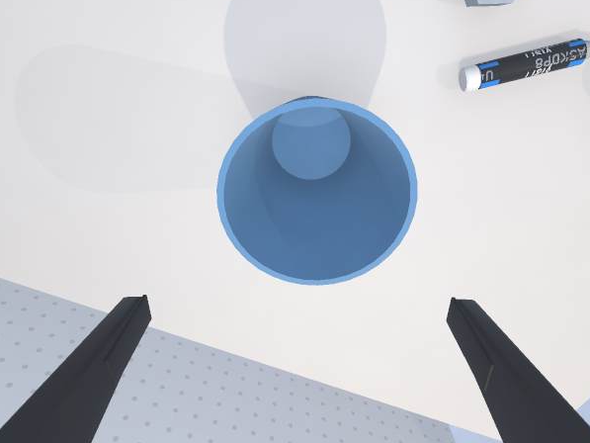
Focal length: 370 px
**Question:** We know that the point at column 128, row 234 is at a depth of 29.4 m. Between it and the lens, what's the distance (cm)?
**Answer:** About 29.4 cm, going by the photo. Is 29.4 m a typo?

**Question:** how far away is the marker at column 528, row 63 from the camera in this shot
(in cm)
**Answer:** The marker at column 528, row 63 sits about 22.2 cm away.

